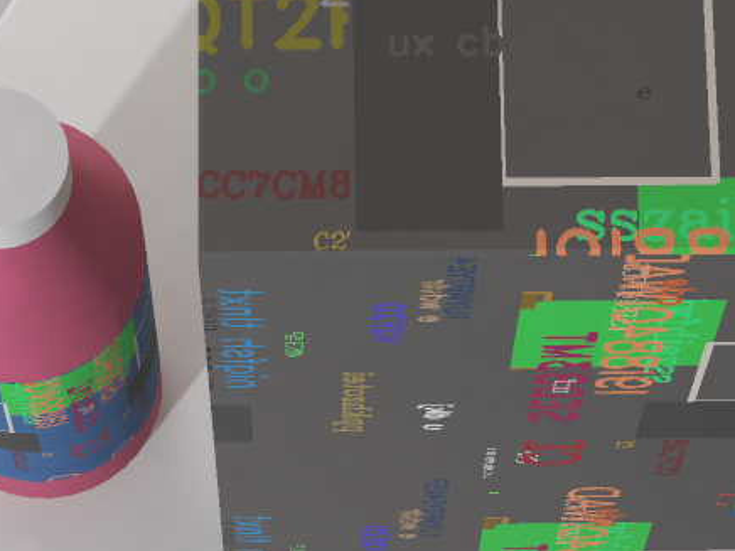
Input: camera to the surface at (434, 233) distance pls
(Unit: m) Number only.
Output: 0.585
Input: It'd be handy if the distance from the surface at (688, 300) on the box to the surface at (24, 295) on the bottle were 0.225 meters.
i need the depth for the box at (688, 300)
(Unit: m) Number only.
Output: 0.608
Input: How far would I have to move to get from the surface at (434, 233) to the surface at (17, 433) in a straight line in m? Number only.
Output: 0.27
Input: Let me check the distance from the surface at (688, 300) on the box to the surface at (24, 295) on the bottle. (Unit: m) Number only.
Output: 0.205
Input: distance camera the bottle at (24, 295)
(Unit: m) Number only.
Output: 0.772
